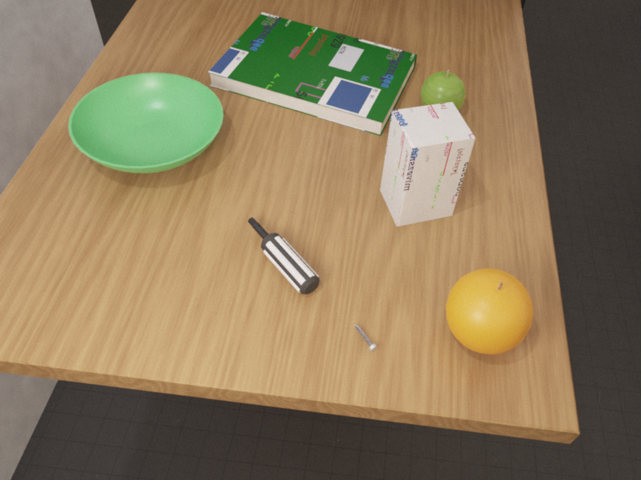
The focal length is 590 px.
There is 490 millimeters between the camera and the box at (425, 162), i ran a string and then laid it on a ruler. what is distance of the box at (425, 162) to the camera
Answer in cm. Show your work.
Distance from the camera ≈ 49.0 cm (your figure)
No estimate is needed, so the answer is 49.0 cm.
